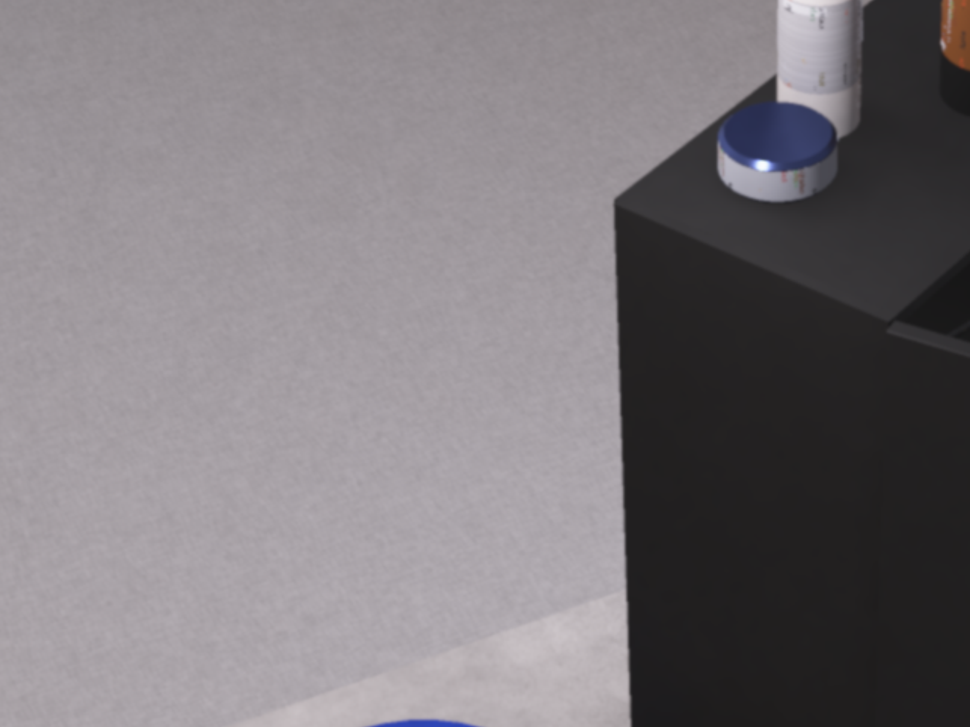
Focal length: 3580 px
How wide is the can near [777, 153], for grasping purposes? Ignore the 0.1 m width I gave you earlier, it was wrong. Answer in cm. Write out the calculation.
Depth ≈ 252.2 cm
Opposite edges: (718, 152), (836, 152)
Size in pixels = 836 - 718 = 118 px
Physical size = depth * size in pixels / focal length = 252.2 * 118 / 3580 = 8.3 cm
